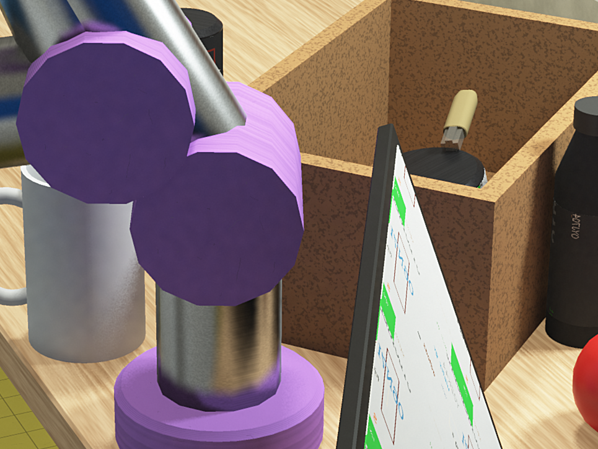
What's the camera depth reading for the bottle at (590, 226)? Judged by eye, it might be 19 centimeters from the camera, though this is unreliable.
128.3 centimeters

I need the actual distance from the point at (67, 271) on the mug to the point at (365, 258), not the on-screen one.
35.1 centimeters

